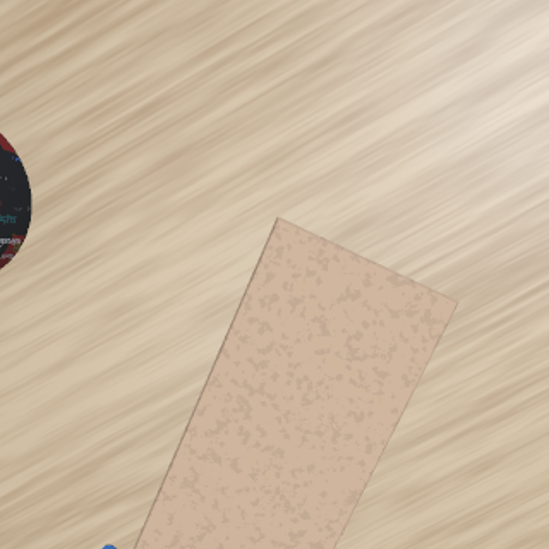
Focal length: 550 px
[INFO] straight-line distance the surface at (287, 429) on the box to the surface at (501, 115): 17 cm
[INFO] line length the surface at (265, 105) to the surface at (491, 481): 20 cm
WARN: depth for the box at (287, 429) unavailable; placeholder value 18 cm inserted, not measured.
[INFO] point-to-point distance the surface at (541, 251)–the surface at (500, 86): 7 cm
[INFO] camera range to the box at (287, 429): 17 cm
